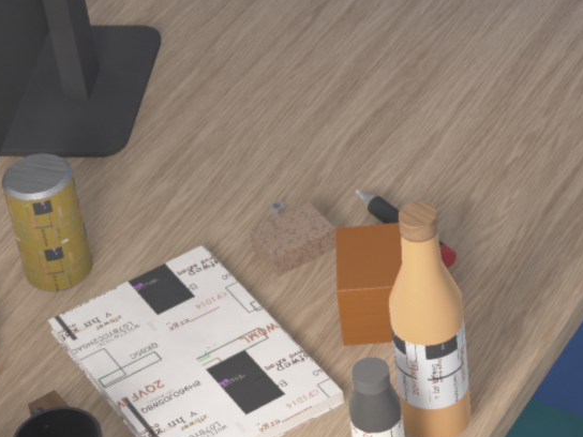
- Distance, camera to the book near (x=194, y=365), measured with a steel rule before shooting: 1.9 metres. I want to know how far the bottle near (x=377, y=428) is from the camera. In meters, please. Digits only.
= 1.72
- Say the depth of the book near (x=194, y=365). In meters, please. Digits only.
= 1.9
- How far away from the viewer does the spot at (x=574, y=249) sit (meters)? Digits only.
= 1.99
